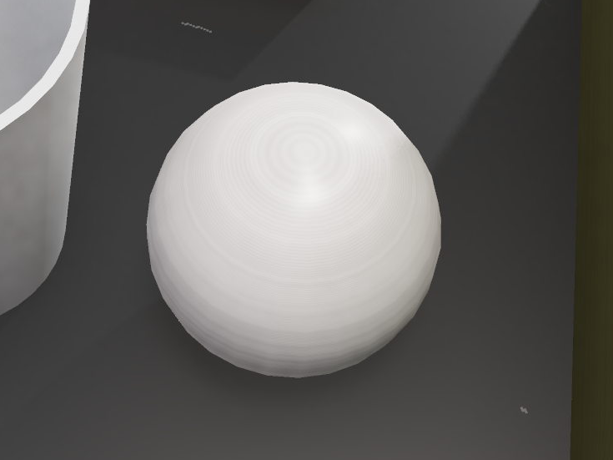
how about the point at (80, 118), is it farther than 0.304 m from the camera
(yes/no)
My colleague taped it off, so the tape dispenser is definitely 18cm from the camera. yes
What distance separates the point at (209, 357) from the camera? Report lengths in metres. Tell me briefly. Looks like 0.382 m.
